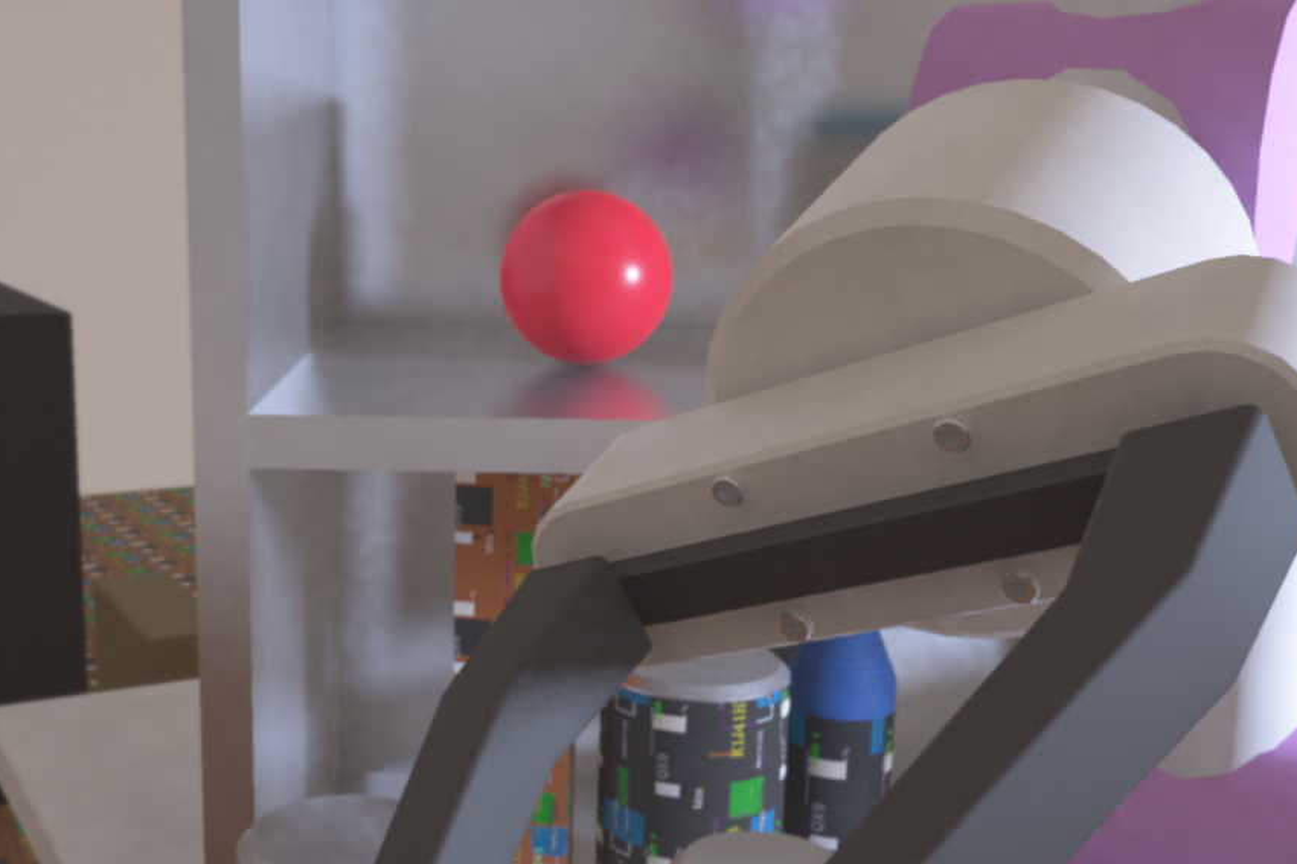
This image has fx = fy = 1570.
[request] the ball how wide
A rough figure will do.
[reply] 0.06 meters.
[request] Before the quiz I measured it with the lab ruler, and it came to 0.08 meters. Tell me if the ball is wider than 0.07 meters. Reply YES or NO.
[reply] YES.
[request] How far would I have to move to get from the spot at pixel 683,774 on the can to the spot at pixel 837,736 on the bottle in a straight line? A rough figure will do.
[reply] 0.13 meters.
